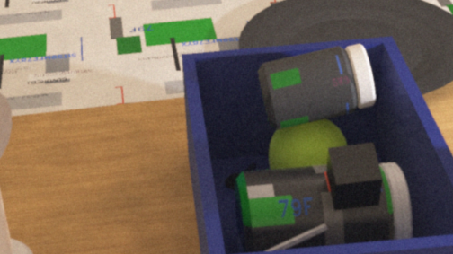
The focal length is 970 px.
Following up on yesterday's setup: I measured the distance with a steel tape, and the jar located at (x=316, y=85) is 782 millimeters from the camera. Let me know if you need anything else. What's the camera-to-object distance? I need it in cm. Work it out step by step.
Distance = 78.2 cm (given)
Answer: 78.2 cm
